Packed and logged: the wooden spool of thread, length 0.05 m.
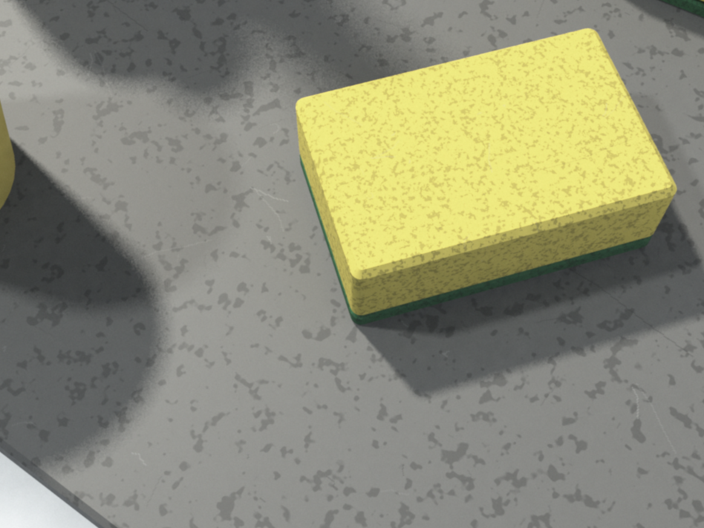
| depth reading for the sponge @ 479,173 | 0.3 m. |
